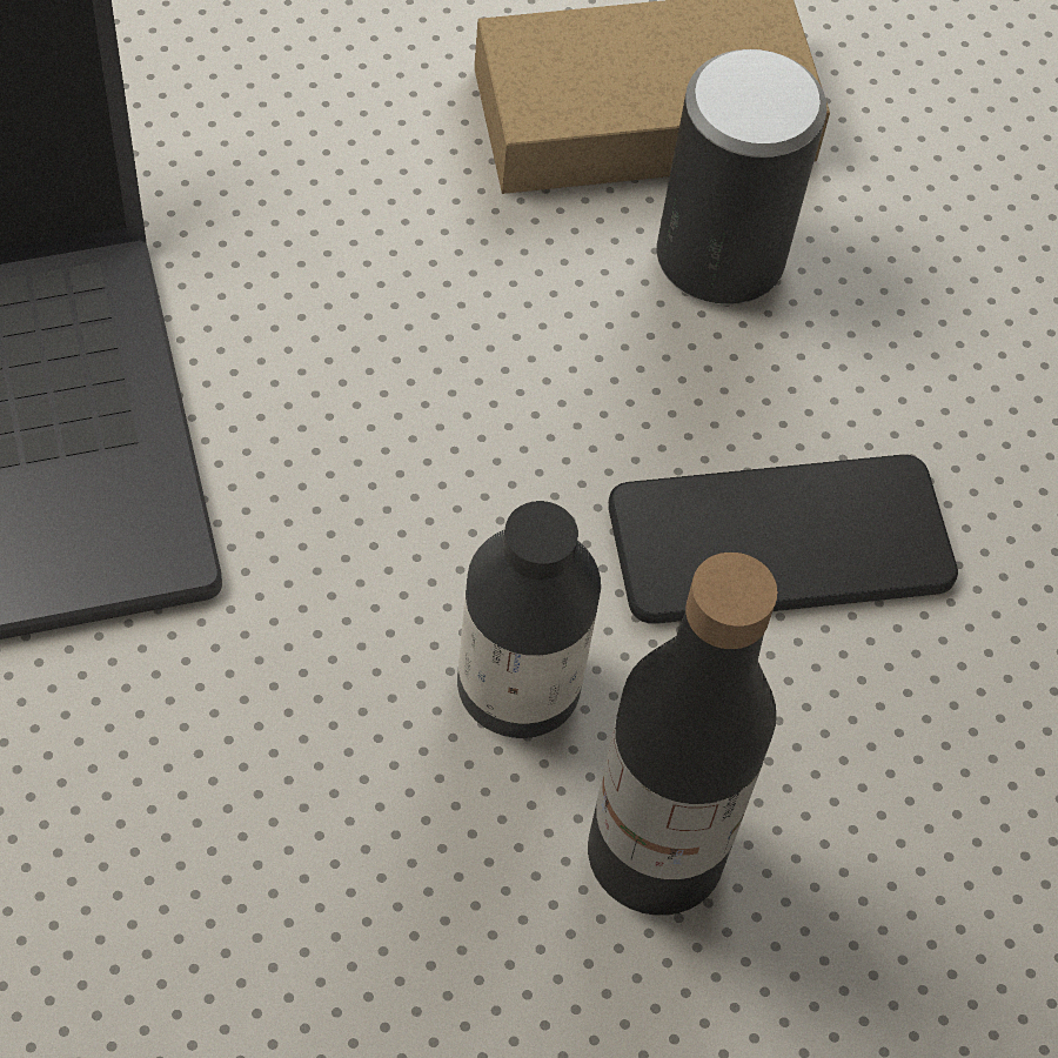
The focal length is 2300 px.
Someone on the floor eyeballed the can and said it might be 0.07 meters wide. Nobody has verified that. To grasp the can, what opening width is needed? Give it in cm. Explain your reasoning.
Depth ~ 109.7 cm
Edges: (672, 163), (805, 190)
Size in the image = sqrt((805 - 672)**2 + (190 - 163)**2) = 136 px
Real size = depth * size in the image / focal length = 109.7 * 136 / 2300 = 6.5 cm
